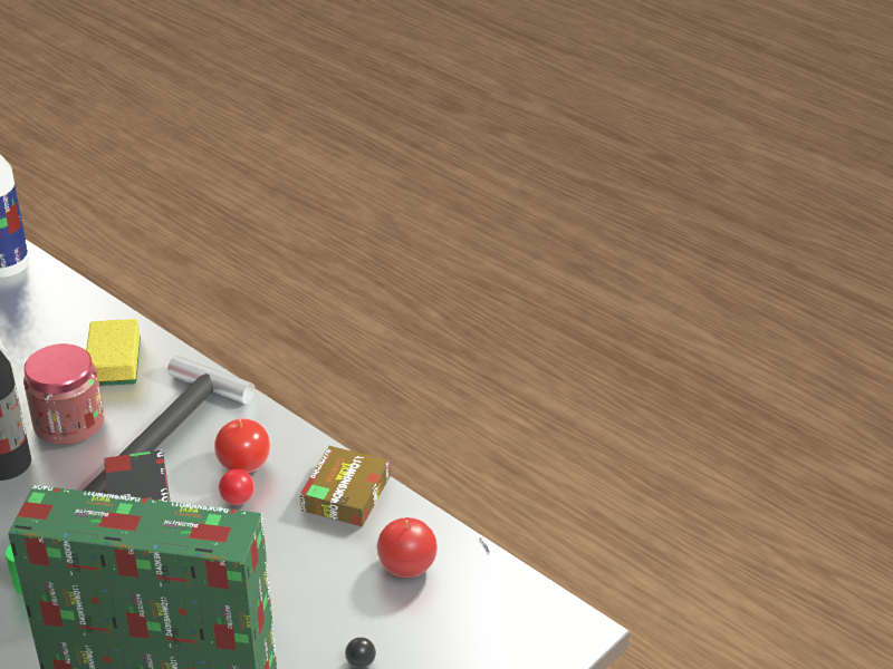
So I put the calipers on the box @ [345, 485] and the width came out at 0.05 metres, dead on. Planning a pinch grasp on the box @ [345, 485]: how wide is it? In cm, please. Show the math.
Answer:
Physical size ~ 5.0 cm (as stated)
Answer: 5.0 cm
